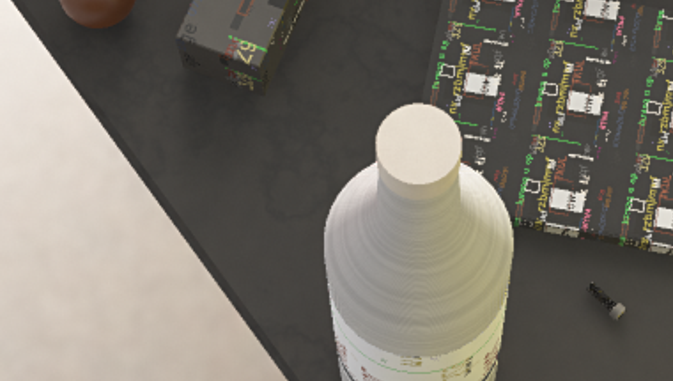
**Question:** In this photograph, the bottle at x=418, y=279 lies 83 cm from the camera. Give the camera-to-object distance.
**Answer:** 83 cm

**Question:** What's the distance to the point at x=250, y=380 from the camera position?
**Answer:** 166.8 cm

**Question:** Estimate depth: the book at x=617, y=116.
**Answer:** 106.8 cm

